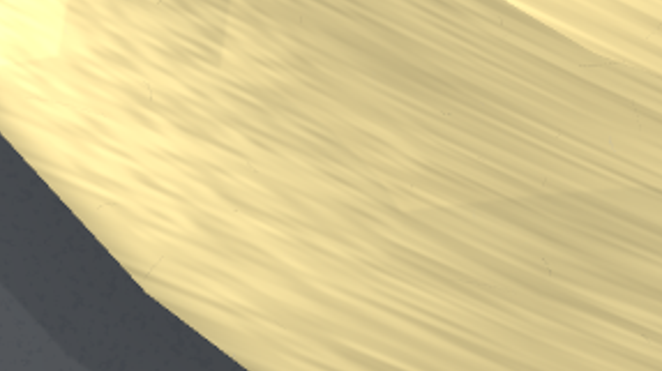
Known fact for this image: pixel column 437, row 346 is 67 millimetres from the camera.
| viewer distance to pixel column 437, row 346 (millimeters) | 67 |
